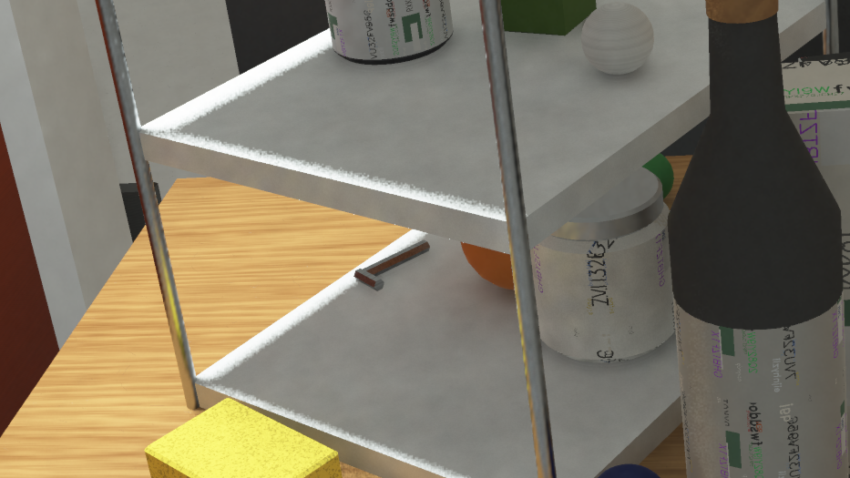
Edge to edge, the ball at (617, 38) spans 39 mm.
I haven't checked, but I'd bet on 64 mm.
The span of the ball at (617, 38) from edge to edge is 39 mm.
